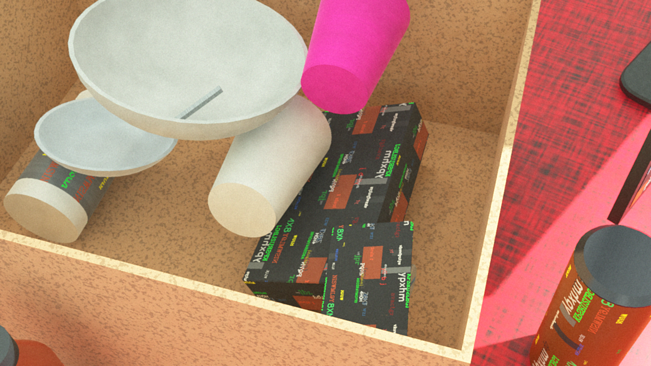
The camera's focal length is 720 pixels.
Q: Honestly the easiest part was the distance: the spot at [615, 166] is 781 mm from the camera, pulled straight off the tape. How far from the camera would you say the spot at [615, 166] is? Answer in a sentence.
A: Seen from the camera, the spot at [615, 166] lies at a depth of 781 mm.
